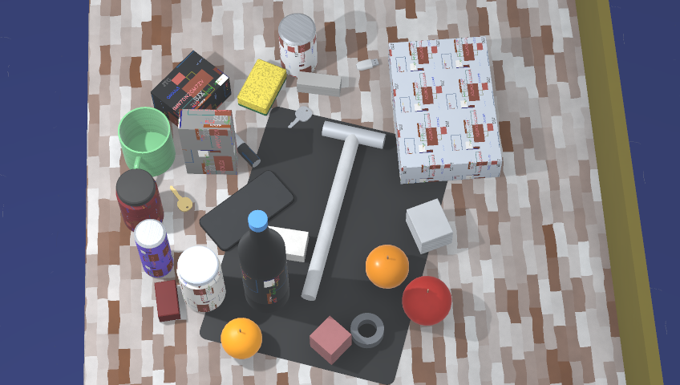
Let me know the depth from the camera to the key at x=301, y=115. Measured from the camera, the key at x=301, y=115 is 296 centimeters away.
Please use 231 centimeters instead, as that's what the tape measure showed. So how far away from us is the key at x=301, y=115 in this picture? The distance between the lens and the key at x=301, y=115 is 231 centimeters.
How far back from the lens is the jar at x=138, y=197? The camera sees the jar at x=138, y=197 at a depth of 215 centimeters.
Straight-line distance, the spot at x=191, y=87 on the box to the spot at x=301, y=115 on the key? From the spot at x=191, y=87 on the box to the spot at x=301, y=115 on the key it is 16 centimeters.
